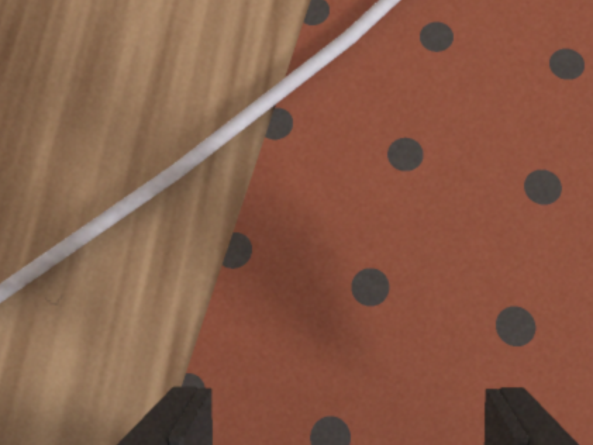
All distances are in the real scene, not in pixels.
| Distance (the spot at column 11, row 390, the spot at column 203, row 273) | 50 millimeters |
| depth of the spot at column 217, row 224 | 146 millimeters |
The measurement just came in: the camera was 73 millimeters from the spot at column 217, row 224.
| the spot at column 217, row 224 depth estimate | 73 millimeters |
